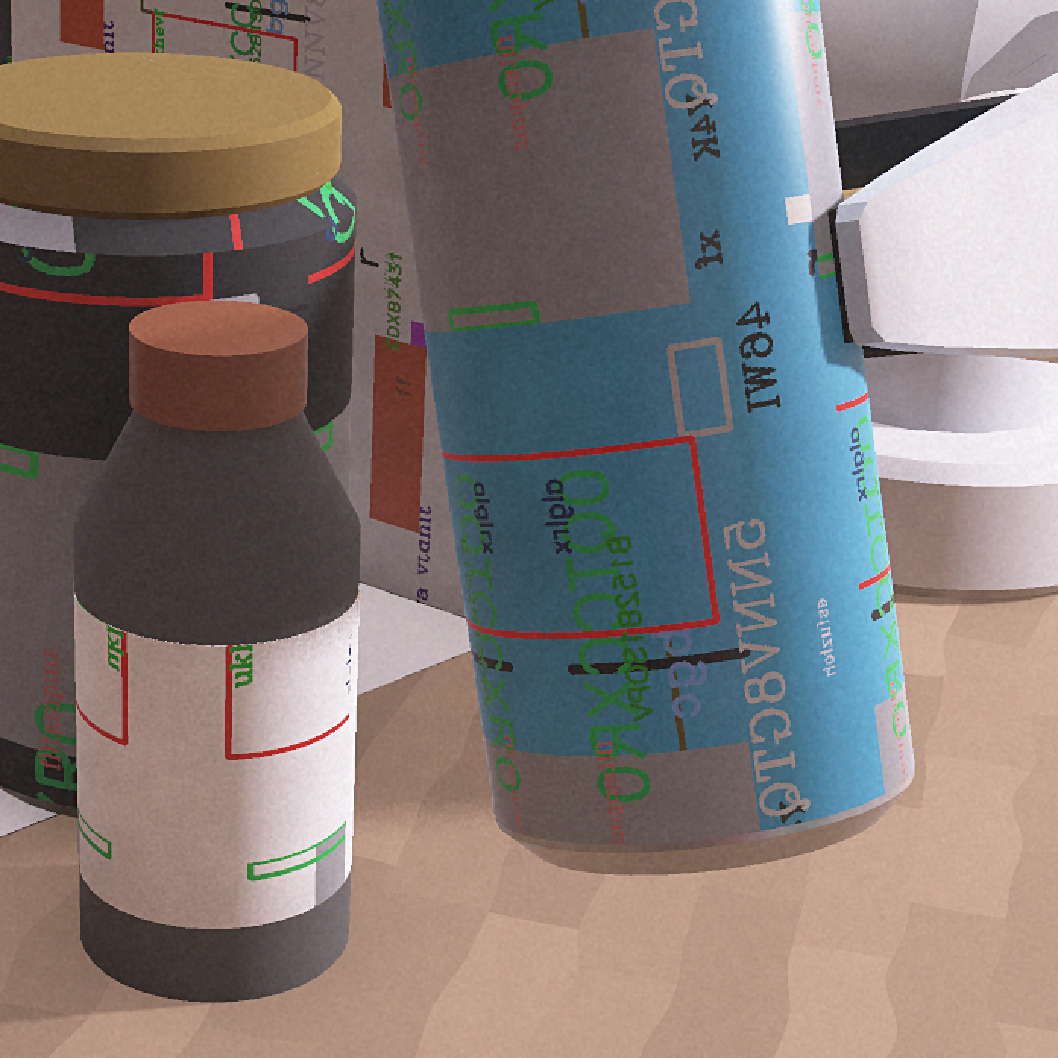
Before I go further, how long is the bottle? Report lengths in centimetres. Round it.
12 centimeters

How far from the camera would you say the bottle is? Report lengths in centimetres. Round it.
42 centimeters

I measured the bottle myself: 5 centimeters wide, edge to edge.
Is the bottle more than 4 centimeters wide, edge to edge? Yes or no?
yes

